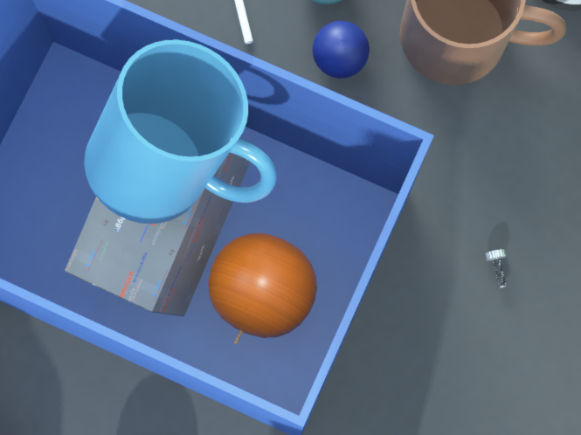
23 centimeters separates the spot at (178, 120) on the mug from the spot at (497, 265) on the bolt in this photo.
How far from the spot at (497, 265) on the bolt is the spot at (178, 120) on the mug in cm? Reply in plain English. 23 cm
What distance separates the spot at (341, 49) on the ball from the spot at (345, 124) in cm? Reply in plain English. 10.2 cm
